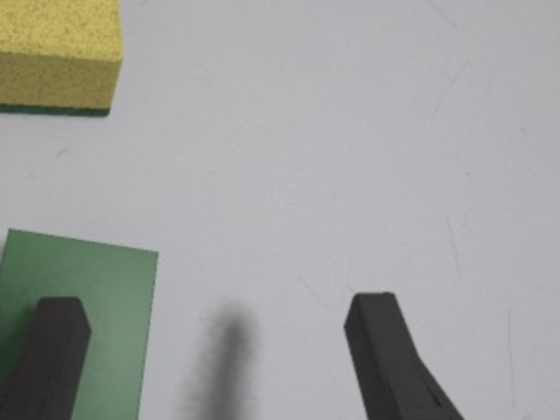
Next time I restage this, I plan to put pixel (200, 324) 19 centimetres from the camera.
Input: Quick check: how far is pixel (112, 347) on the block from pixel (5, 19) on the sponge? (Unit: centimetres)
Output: 9.6
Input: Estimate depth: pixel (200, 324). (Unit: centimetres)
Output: 15.6
